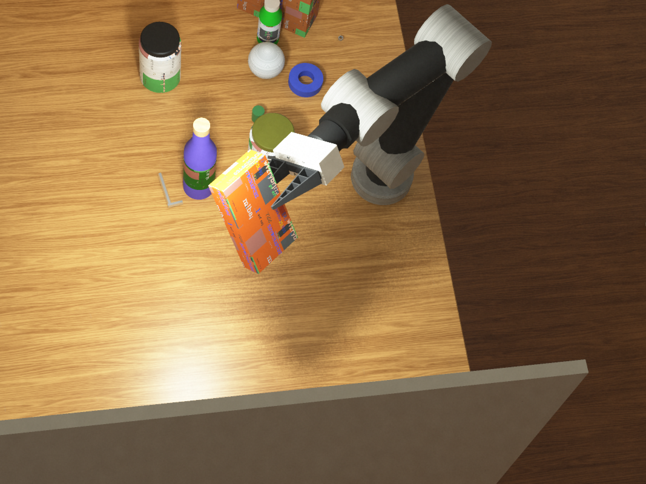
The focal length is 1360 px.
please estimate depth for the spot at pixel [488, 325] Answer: 3.31 m.
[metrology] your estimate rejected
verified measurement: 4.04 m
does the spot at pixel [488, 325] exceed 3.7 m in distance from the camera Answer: Yes.
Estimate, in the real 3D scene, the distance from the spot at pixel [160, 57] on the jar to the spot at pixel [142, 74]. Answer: 0.11 m.
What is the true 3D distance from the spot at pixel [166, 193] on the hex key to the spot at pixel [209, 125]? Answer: 0.29 m.
